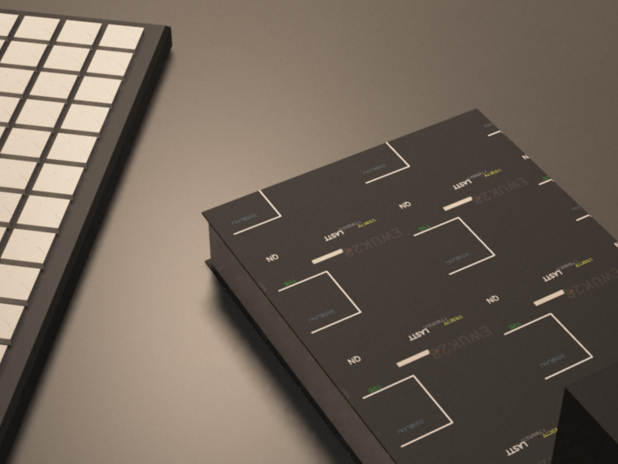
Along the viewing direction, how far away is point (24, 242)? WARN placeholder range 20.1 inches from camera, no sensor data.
21.4 inches.
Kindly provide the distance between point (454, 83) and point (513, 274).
It's about 5.8 inches.
